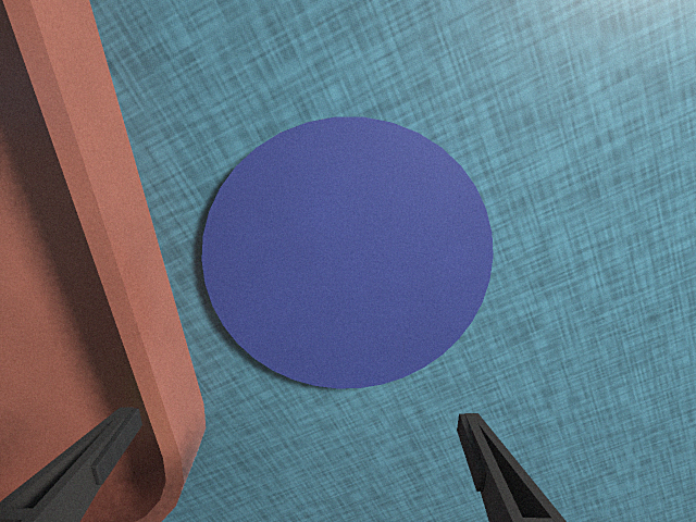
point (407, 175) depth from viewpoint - 13 cm.
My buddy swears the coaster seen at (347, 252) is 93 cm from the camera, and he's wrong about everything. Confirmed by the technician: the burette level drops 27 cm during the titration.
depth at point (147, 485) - 17 cm.
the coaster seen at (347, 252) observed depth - 14 cm.
